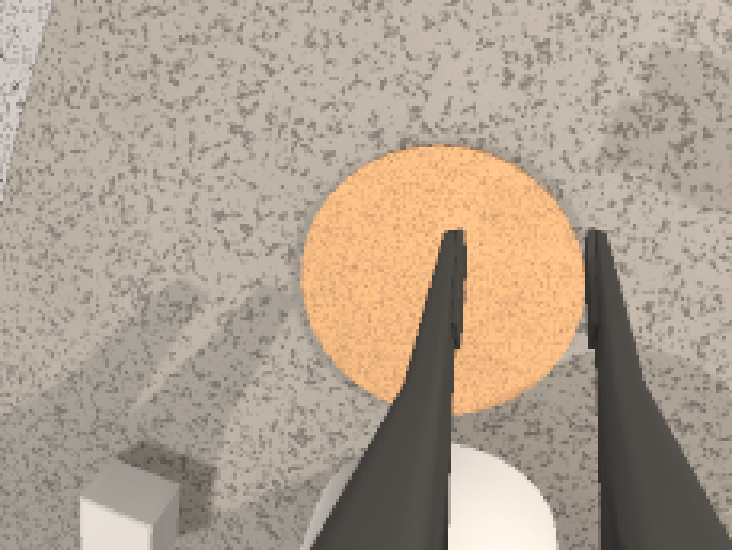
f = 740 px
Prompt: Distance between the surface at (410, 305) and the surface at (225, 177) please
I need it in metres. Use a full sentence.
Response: A string stretched from the surface at (410, 305) to the surface at (225, 177) would measure 0.07 m.

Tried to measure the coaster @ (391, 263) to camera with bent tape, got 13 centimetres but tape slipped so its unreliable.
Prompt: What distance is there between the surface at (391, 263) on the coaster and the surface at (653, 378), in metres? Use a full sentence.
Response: The segment joining the surface at (391, 263) on the coaster and the surface at (653, 378) has a length of 0.092 m.

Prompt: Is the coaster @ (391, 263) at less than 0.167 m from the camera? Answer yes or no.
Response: No.

